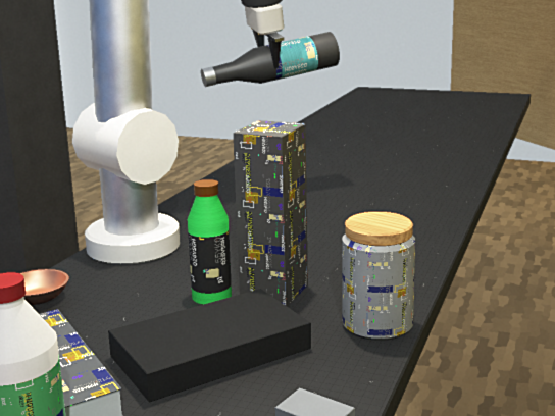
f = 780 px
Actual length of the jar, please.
14.3 cm
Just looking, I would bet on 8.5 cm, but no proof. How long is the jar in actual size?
14.3 cm
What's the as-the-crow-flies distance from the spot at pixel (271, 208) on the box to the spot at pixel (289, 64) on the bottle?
41.7 cm
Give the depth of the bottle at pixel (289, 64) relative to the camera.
129.2 cm
